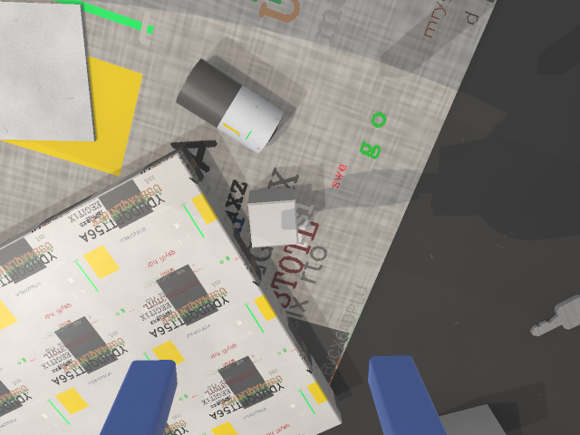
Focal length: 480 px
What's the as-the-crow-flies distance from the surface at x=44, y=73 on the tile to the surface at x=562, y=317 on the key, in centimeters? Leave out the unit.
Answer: 34.5
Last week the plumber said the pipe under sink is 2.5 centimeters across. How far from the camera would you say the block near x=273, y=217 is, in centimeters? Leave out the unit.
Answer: 25.8
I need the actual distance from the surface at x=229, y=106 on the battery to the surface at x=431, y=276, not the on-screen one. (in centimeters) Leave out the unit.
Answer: 16.7
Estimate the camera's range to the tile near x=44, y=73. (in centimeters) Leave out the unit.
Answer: 25.1
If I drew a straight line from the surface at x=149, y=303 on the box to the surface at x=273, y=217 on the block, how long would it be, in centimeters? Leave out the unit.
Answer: 8.7
